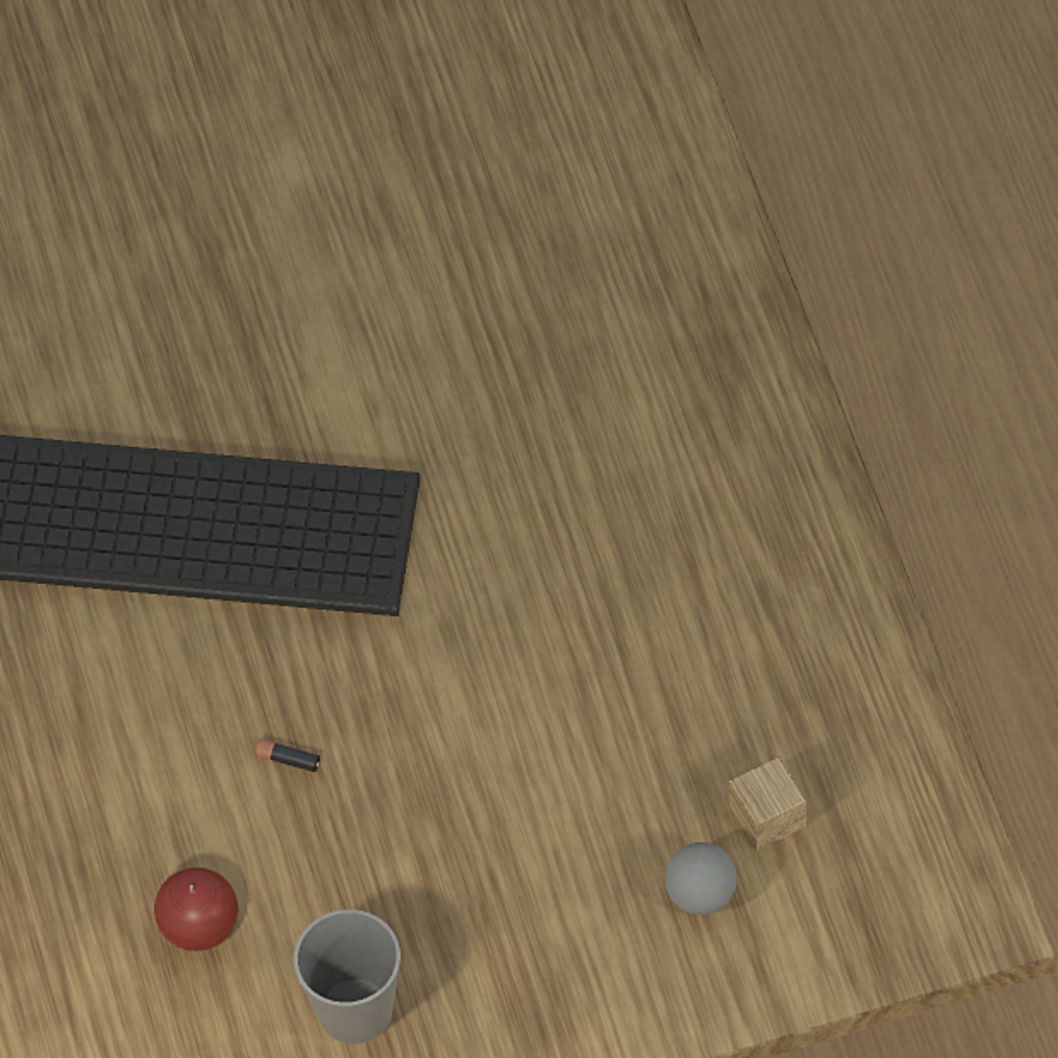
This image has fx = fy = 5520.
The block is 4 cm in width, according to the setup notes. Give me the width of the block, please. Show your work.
True span = 4.0 cm (given)
No estimate is needed, so the answer is 4.0 cm.
